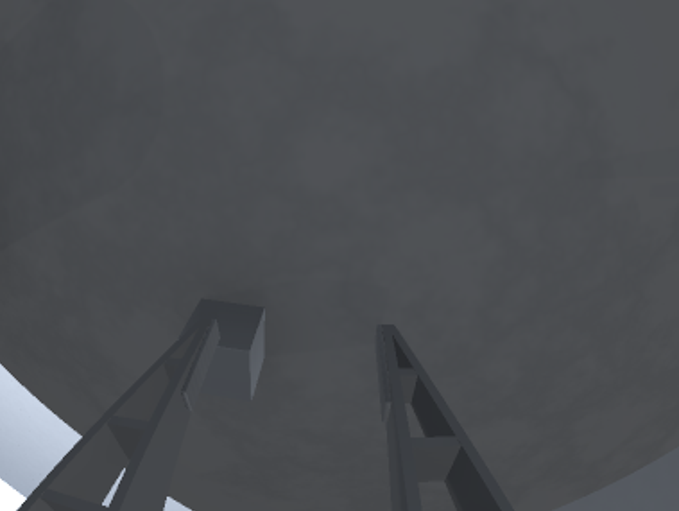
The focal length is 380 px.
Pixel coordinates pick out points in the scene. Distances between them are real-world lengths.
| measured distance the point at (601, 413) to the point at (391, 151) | 21.8 centimetres |
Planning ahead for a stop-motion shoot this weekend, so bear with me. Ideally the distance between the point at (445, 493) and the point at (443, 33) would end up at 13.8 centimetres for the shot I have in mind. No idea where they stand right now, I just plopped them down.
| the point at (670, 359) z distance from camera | 17.6 centimetres |
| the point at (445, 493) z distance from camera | 24.5 centimetres |
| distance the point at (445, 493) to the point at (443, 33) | 29.2 centimetres |
